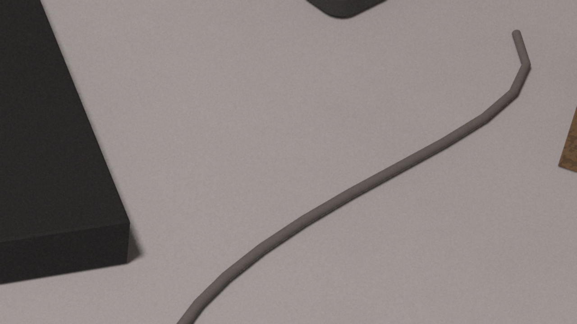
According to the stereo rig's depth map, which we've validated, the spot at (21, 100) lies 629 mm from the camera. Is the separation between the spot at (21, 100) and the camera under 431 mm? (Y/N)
N
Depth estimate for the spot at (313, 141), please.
about 669 mm
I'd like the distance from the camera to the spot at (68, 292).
about 587 mm
